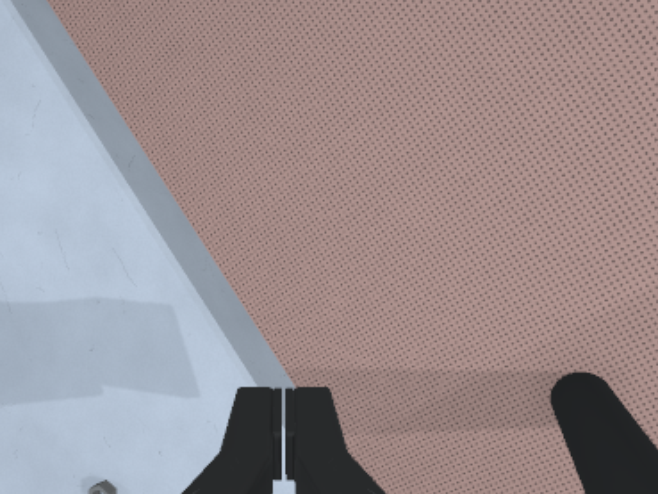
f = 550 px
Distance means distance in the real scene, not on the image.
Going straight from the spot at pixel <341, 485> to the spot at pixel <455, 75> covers 35.2 in.
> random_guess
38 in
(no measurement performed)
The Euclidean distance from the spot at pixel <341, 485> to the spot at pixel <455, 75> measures 35.2 in.
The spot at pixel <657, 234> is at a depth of 33.6 in.
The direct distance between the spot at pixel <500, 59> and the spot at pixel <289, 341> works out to 22.6 in.
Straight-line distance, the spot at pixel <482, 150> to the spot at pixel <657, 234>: 11 in.
